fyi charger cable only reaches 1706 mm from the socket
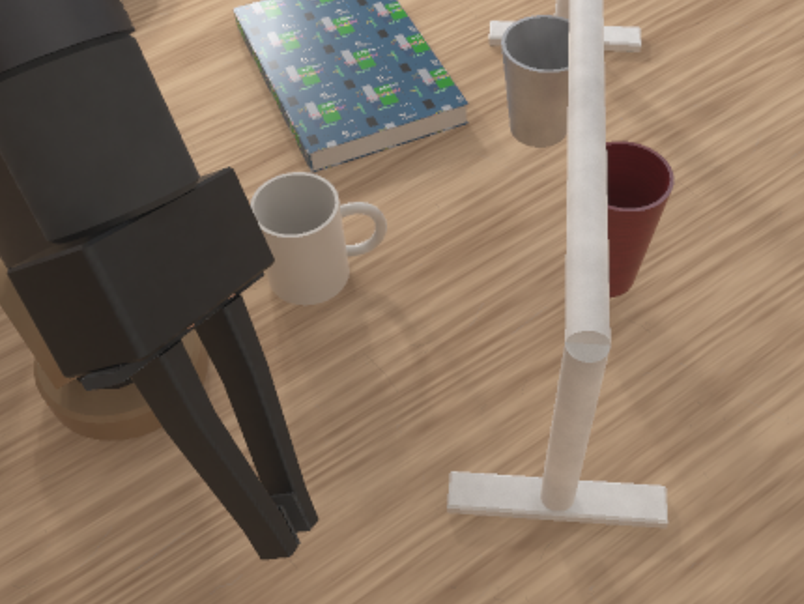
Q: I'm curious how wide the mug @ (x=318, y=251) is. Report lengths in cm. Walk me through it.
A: Distance ≈ 78.2 cm
Endpoints: (256, 193), (348, 270)
Apparent size = sqrt((348 - 256)^2 + (270 - 193)^2) = 120 px
Focal length ≈ 940 px
Real size = distance * apparent size / focal length = 78.2 * 120 / 940 = 10.0 cm
